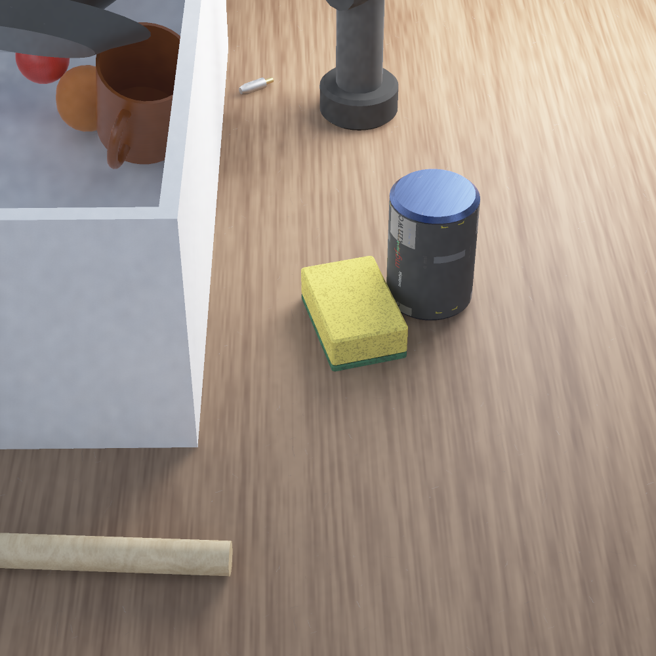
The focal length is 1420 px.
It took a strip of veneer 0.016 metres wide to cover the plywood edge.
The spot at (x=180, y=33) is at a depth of 1.515 metres.
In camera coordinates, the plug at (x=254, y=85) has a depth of 1.465 metres.
